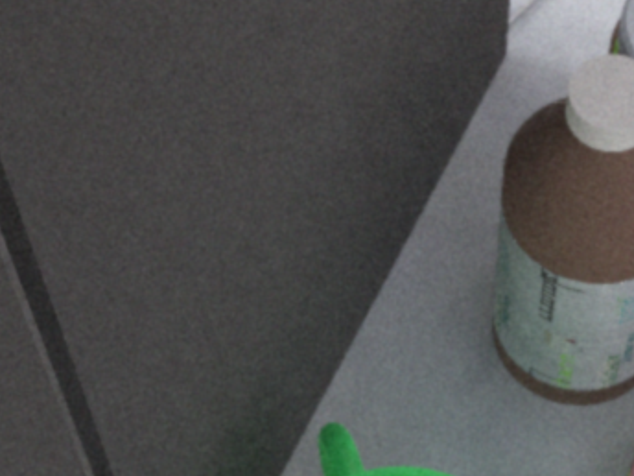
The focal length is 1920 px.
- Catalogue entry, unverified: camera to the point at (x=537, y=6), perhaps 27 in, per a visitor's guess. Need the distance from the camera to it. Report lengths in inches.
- 33.7 in
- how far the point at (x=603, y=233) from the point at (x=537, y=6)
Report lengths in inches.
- 9.1 in
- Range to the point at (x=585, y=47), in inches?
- 33.3 in
